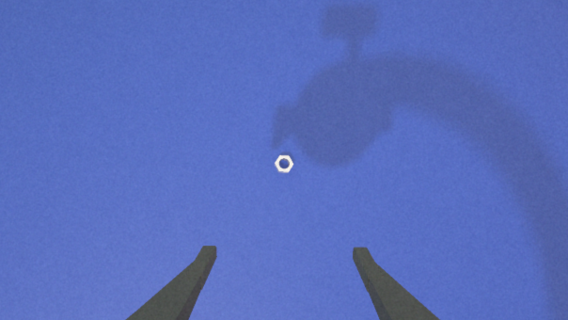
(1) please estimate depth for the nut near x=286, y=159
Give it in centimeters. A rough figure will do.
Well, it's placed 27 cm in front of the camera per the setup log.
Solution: 27 cm.
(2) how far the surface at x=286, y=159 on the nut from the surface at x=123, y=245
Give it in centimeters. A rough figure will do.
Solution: 17 cm.
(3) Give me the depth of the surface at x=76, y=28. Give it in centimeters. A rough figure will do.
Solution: 28 cm.
